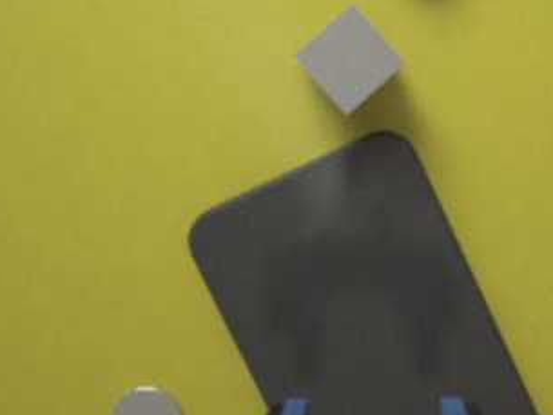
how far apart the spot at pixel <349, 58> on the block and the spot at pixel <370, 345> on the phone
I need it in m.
About 0.085 metres.
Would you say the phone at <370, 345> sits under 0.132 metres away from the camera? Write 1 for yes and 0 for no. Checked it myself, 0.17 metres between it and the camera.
0
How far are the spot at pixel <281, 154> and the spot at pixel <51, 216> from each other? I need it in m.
About 0.069 metres.
